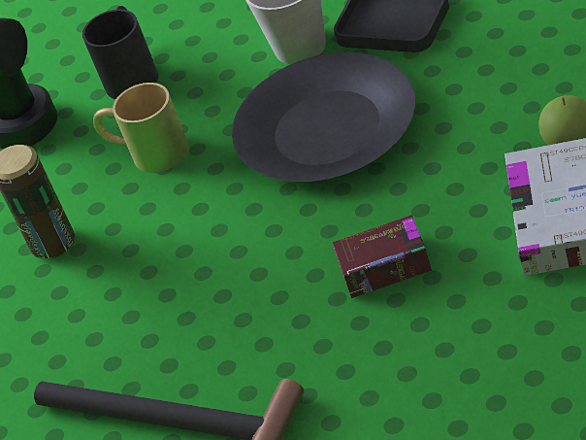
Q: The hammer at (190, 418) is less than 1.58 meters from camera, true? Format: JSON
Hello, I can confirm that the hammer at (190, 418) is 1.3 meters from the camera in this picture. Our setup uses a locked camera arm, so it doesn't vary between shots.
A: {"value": true}
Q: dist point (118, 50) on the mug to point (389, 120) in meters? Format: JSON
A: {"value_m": 0.25}
